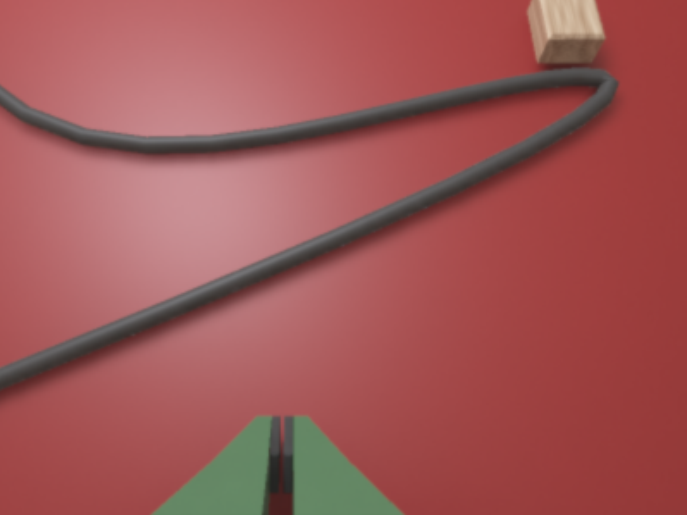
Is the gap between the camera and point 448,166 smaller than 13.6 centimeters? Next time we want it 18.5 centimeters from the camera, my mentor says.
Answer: no
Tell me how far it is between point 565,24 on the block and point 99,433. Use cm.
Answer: Around 20.7 centimeters, point to point.
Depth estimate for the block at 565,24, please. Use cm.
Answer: The camera is 20.9 centimeters from the block at 565,24.
